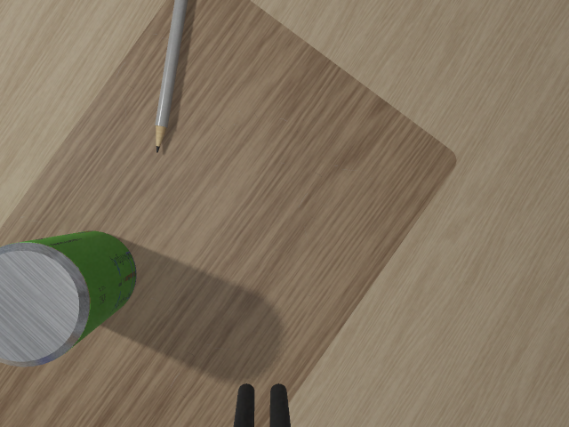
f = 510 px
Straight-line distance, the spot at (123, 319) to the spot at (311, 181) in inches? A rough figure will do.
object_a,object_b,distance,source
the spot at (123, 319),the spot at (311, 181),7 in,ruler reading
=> 7 in
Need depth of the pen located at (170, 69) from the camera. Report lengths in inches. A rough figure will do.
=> 15 in
